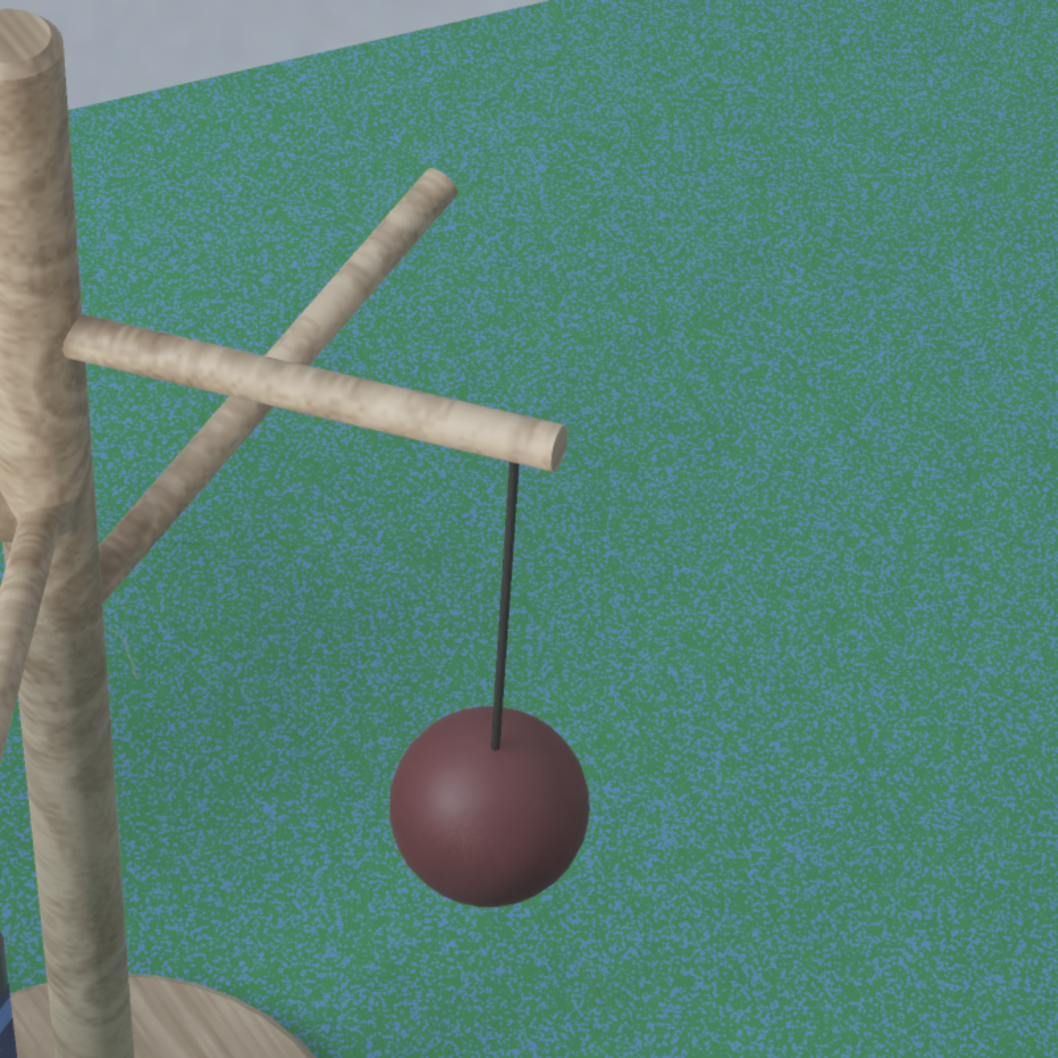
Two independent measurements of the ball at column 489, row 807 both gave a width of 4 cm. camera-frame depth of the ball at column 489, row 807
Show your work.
Real size = 4.0 cm (as stated)
Opposite edges: (390, 806), (589, 806)
Apparent size = 589 - 390 = 199 px
Focal length ~ 3250 px
Distance from the camera = focal length * real size / apparent size = 3250 * 4.0 / 199 = 65.3 cm
